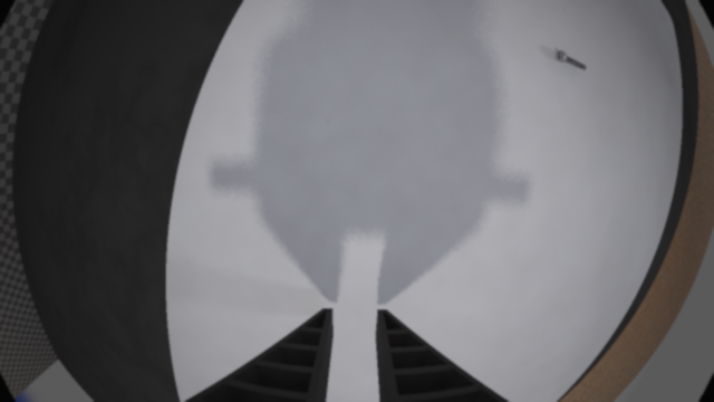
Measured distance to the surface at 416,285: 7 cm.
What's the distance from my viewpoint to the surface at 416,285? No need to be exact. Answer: 7 cm.
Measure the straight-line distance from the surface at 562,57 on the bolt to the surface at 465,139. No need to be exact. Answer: About 5 cm.
